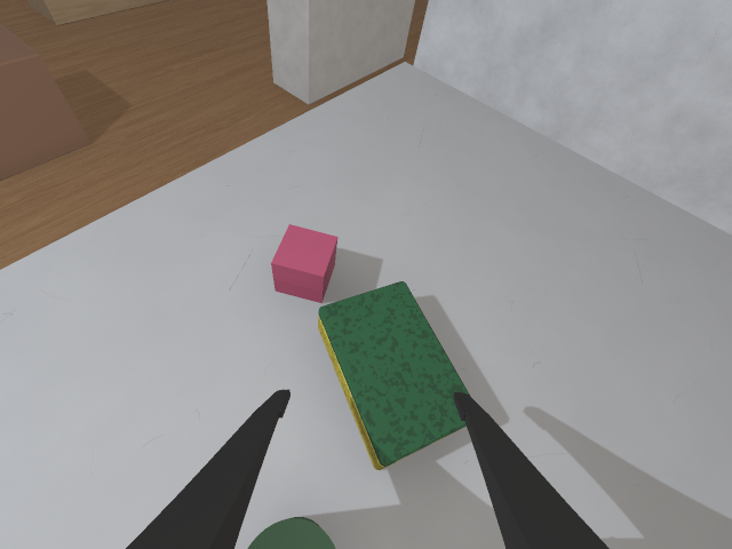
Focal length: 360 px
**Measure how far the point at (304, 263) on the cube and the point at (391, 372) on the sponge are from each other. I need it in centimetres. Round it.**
9

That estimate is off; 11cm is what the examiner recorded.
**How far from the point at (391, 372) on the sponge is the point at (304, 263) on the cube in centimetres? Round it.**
11

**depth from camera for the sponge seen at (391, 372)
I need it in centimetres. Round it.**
26

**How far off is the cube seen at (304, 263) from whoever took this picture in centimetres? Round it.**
29

